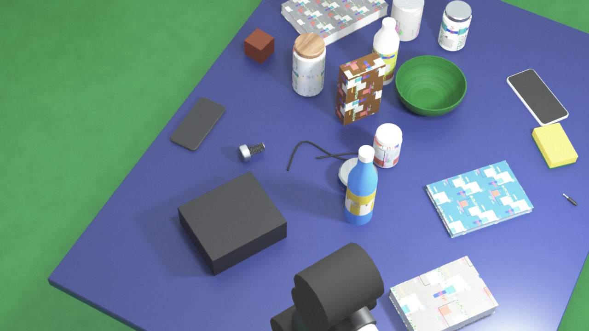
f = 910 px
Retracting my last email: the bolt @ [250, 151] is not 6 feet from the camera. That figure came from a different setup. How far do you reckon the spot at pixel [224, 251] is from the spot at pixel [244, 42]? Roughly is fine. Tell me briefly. Looks like 2 feet.
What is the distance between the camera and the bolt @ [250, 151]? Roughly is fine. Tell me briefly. Looks like 7 feet.
